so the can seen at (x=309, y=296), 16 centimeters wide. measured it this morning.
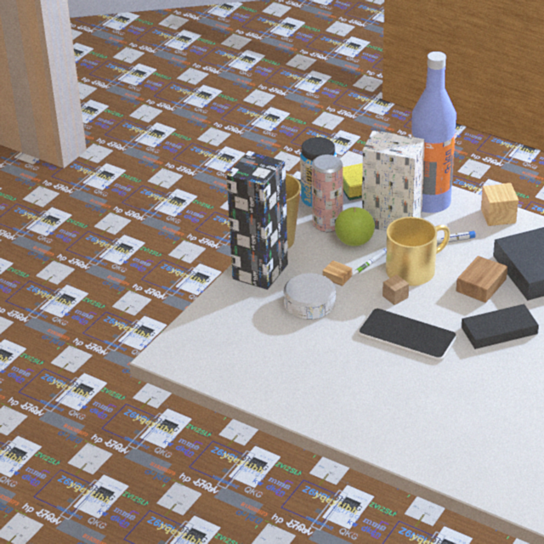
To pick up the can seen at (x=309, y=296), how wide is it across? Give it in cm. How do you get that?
Real span ~ 16.0 cm (your figure)
So the width is 16.0 cm.
